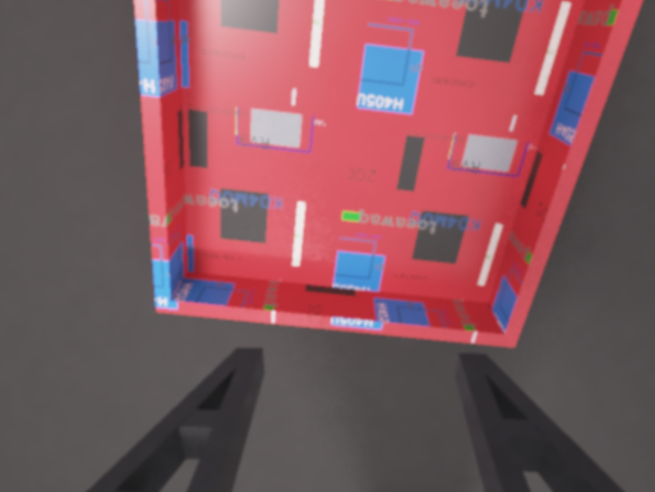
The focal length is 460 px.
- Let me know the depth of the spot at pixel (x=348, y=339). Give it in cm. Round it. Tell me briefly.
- The spot at pixel (x=348, y=339) sits about 27 cm away.
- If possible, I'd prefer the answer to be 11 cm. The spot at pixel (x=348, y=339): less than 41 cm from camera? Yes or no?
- yes
